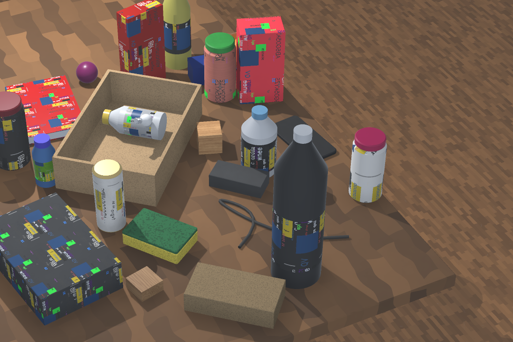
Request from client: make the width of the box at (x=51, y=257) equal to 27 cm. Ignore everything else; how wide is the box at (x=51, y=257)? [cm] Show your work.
Depth ≈ 202.4 cm
Edges: (13, 287), (87, 226)
Size in pixels = √((87 − 13)² + (287 − 226)²) = 96 px
Focal length ≈ 1180 px
Actual size = depth × size in pixels / focal length = 202.4 × 96 / 1180 = 16.5 cm
